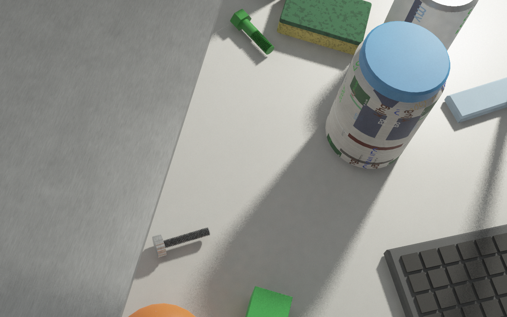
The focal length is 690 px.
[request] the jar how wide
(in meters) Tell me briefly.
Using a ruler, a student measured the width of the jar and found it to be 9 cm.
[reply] The width across the jar works out to 0.09 m.
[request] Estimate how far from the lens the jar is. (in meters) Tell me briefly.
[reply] The depth of the jar is 0.641 m.
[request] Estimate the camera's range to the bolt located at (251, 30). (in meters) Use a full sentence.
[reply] Measured from the camera, the bolt located at (251, 30) is 0.816 m away.
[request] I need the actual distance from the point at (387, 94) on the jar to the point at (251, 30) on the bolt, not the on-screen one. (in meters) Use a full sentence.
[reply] The distance from the point at (387, 94) on the jar to the point at (251, 30) on the bolt is 0.235 m.
